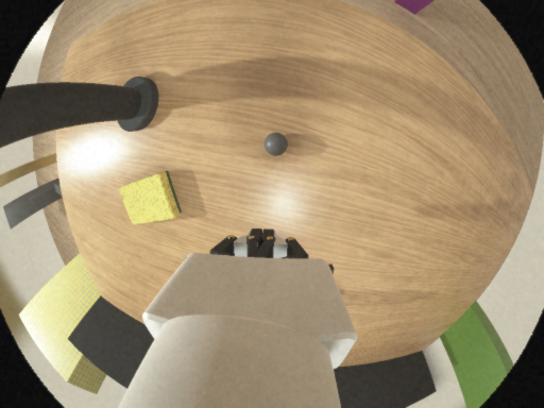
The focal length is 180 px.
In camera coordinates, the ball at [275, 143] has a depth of 7.6 in.
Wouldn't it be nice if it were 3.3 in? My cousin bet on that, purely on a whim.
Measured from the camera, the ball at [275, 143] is 7.6 in away.
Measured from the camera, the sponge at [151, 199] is 9.4 in away.
